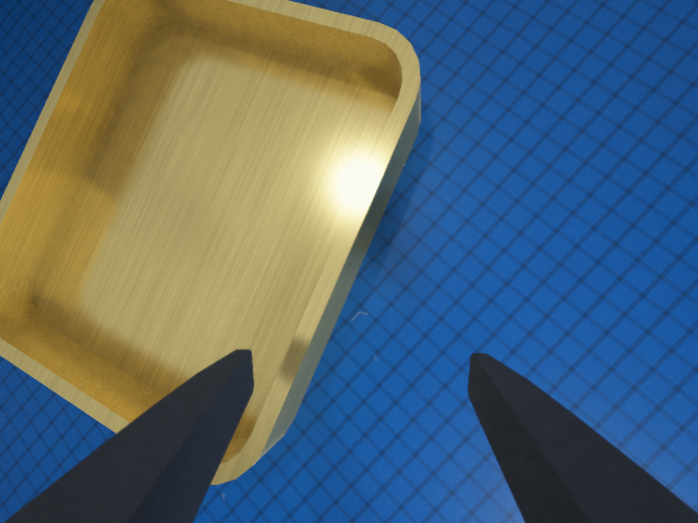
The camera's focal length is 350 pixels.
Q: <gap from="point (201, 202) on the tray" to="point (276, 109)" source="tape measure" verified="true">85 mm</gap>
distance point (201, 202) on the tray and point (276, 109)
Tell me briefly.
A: From point (201, 202) on the tray to point (276, 109) it is 85 mm.
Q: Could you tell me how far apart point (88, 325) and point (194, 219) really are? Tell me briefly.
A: The direct distance between point (88, 325) and point (194, 219) works out to 113 mm.
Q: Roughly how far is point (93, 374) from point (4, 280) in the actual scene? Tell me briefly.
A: A straight line from point (93, 374) to point (4, 280) would be 102 mm long.
